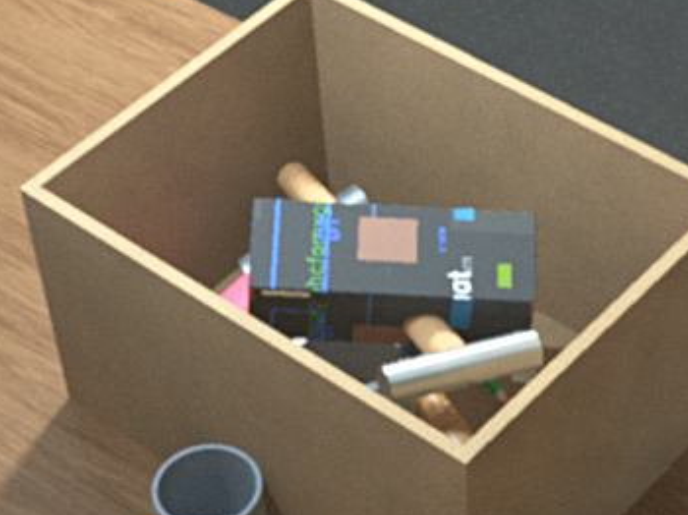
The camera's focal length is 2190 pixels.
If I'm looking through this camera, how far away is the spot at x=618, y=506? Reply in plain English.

1.56 m from the camera.

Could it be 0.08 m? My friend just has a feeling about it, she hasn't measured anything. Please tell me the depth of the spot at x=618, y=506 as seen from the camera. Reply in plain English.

Close to 1.56 m.

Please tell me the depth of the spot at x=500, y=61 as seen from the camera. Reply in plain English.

The camera is 3.36 m from the spot at x=500, y=61.

